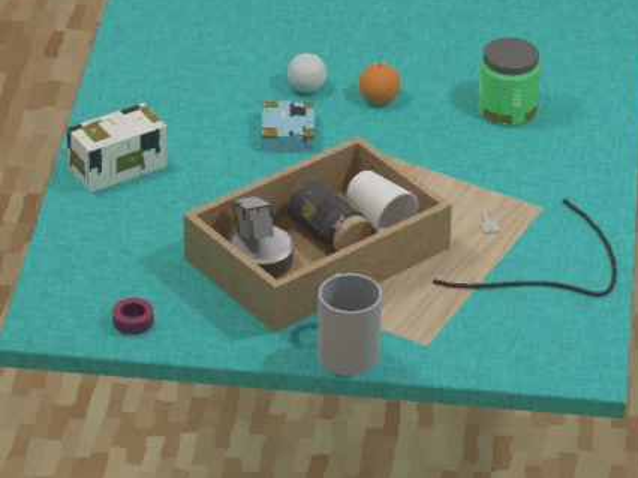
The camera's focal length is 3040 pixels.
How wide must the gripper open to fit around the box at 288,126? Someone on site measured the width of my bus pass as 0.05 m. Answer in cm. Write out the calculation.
Distance: about 430.4 cm
Opposite edges: (262, 125), (313, 125)
Apparent size = 313 - 262 = 51 px
Real size = distance * apparent size / focal length = 430.4 * 51 / 3040 = 7.2 cm
